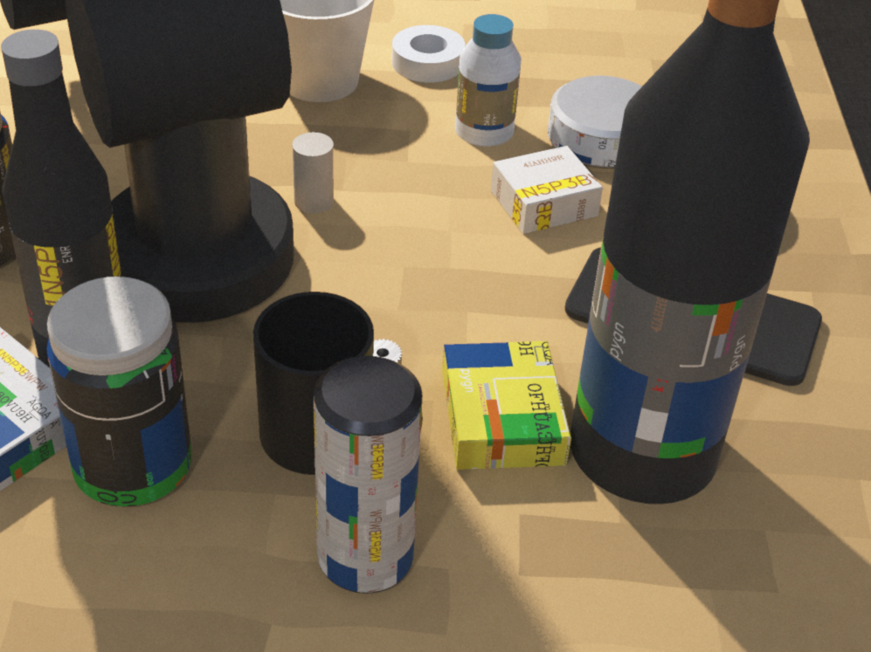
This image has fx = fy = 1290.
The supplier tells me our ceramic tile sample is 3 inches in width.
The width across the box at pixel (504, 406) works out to 3 inches.
